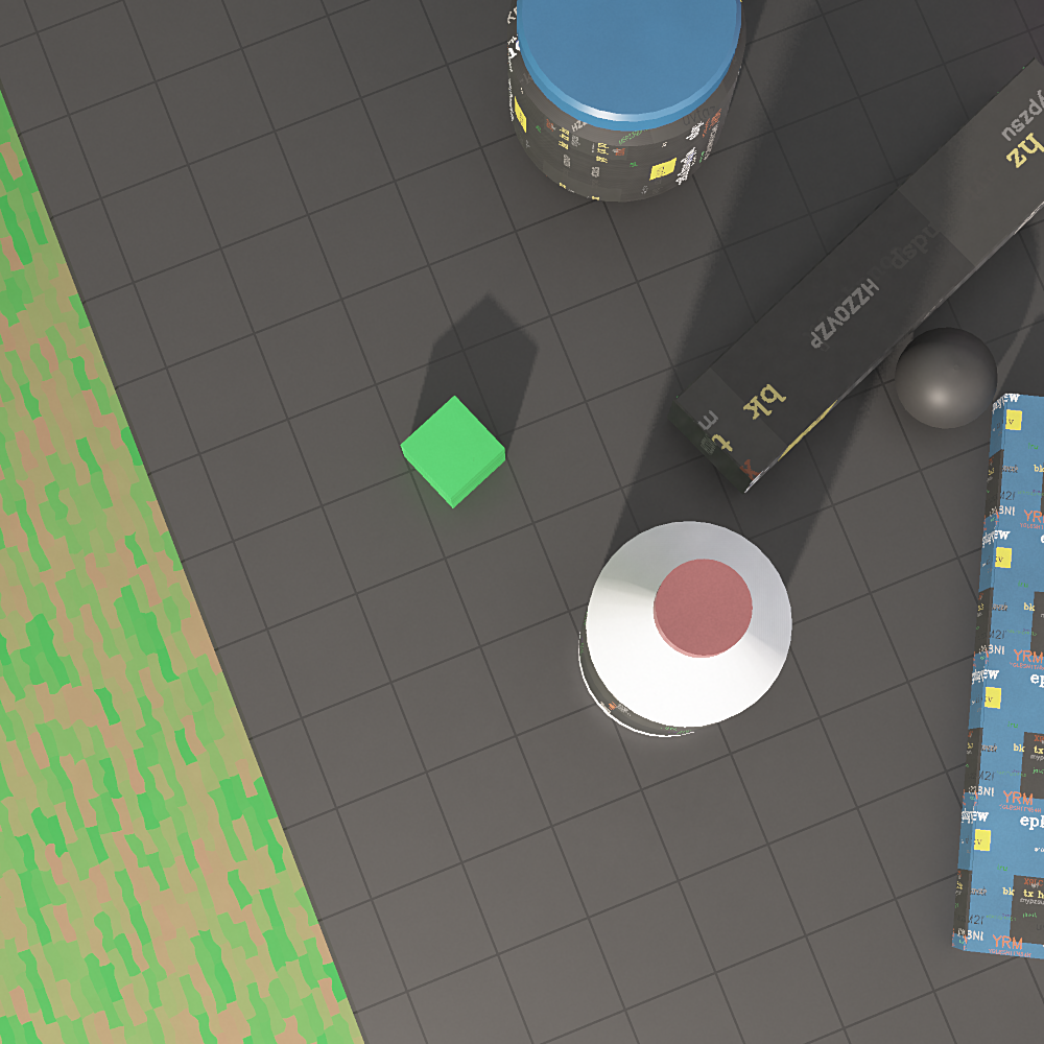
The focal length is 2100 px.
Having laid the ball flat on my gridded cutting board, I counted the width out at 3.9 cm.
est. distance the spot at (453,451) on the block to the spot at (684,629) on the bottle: 19.4 cm
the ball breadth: 3.9 cm
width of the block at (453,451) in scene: 3 cm
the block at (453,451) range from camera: 81.4 cm
